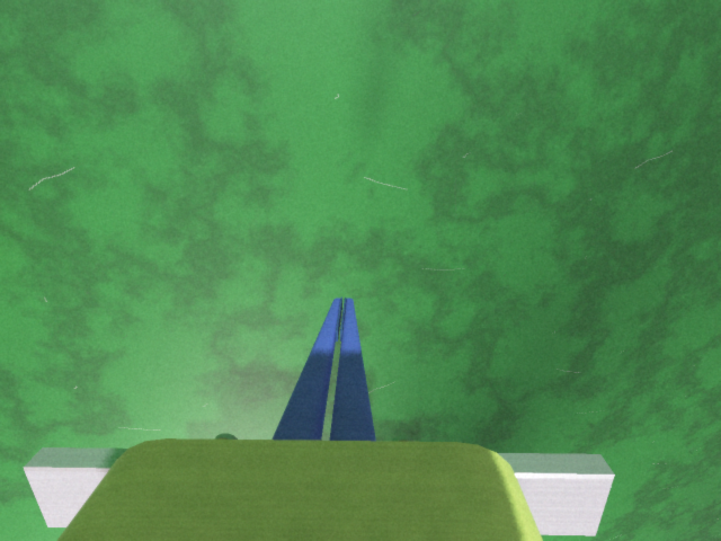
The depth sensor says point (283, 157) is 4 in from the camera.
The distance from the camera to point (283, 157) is 4 in.
